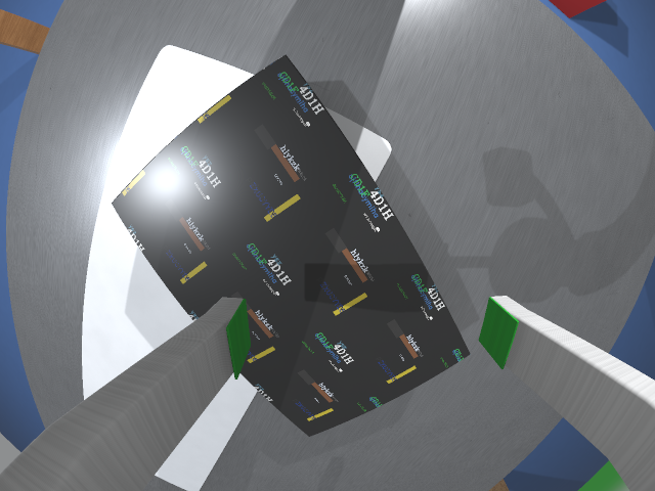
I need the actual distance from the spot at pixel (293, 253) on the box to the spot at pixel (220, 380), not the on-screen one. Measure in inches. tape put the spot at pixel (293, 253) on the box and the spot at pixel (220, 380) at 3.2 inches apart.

3.2 inches

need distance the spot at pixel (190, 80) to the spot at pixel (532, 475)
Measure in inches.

111 inches

